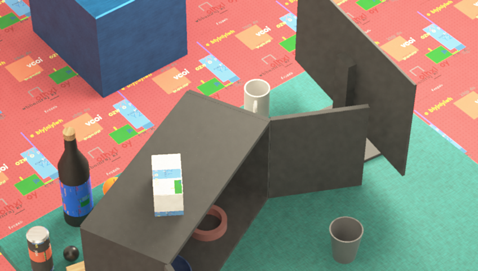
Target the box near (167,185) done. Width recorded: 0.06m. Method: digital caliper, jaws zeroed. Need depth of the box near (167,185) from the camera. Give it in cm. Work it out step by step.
Actual span = 6.0 cm, as given
Edge pixels: (153, 185), (181, 184)
Span in the image = √((181 − 153)² + (185 − 184)²) = 28 px
Focal length ≈ 1340 px
Depth = focal length × actual span / span in the image = 1340 × 6.0 / 28 = 287.1 cm
